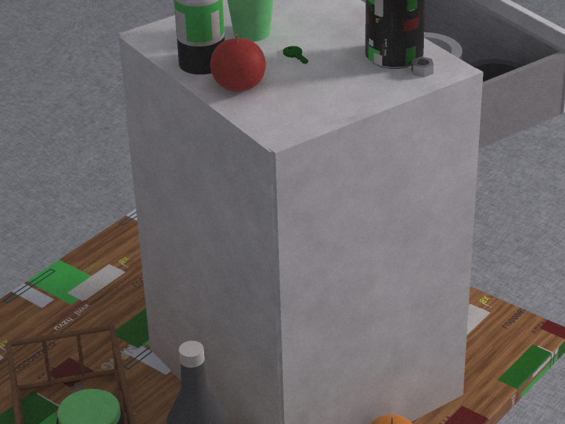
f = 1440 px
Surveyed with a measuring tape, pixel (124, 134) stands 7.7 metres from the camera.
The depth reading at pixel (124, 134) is 7.7 metres.
